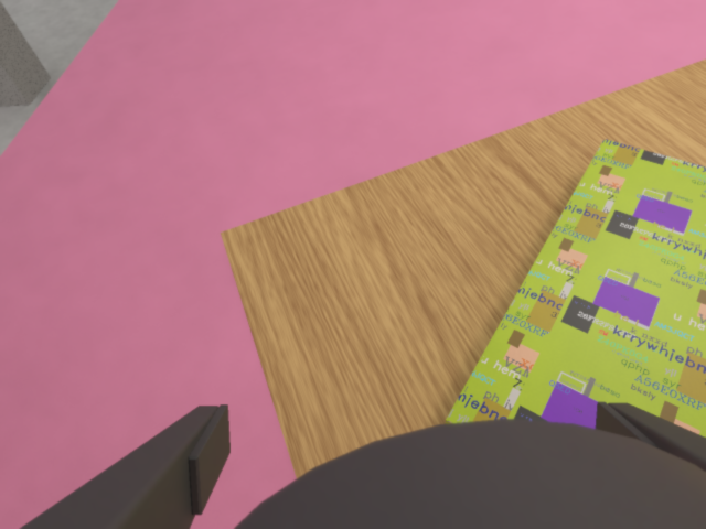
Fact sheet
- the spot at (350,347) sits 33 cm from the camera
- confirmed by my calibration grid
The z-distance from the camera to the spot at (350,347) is 33 cm.
